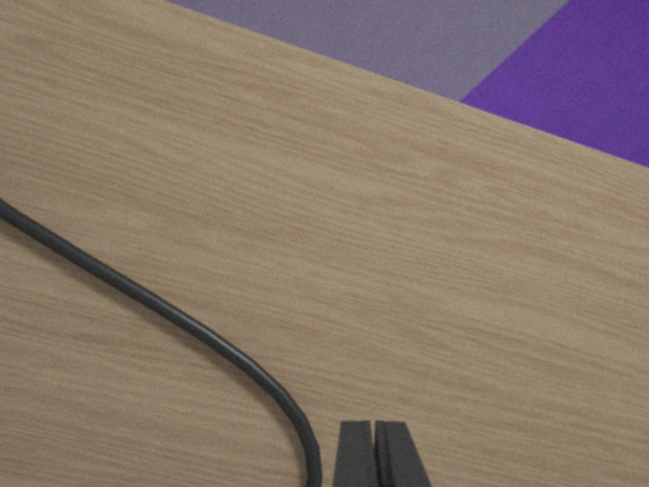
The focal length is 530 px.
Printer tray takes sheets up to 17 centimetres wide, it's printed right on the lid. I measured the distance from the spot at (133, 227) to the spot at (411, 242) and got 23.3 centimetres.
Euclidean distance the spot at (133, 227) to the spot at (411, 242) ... 23.3 centimetres
